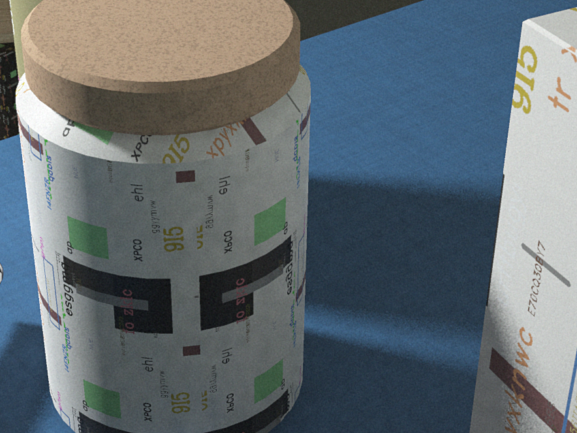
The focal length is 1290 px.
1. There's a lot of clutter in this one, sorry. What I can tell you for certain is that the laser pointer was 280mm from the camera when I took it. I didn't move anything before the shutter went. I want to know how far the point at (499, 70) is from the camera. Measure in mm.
594
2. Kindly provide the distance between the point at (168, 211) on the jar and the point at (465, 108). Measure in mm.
265
